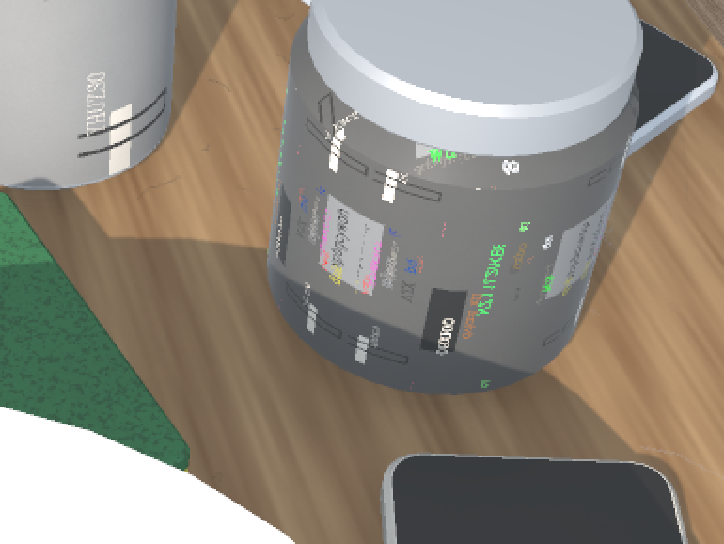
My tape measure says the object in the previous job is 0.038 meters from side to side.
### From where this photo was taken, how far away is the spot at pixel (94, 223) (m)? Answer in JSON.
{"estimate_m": 0.456}

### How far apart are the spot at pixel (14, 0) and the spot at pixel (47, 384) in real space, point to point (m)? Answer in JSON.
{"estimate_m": 0.103}

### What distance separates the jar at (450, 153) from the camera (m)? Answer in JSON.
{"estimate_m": 0.369}

